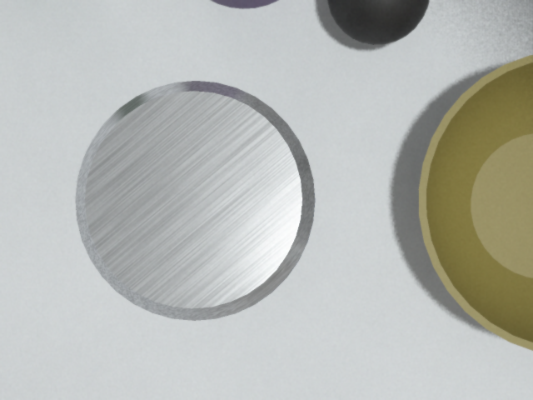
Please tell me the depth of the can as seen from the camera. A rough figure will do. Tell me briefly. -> Roughly 24 cm.
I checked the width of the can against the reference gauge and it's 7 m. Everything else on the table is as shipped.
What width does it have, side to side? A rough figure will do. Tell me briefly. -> That 7 m doesn't fit this picture. I'd estimate 7 cm.
